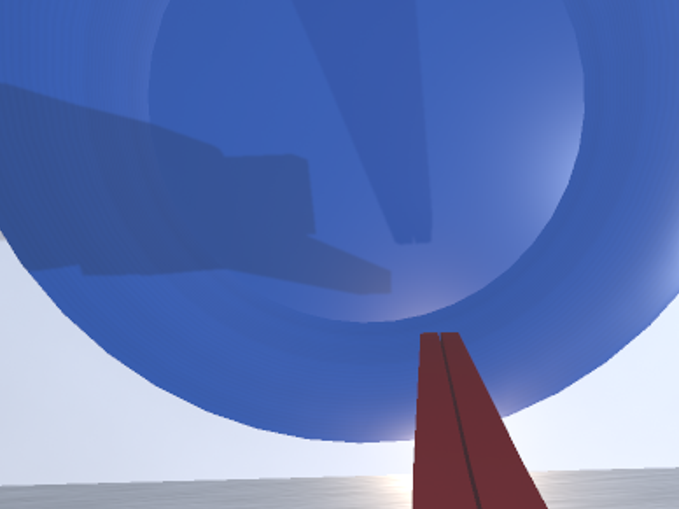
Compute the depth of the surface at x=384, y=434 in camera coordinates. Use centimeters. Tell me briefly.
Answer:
Maybe 17.2 centimetres.
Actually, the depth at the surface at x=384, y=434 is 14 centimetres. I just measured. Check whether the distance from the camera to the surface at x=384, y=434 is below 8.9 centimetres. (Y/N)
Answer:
N.
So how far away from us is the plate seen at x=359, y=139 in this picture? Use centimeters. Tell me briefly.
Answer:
The depth is 11.1 centimetres.
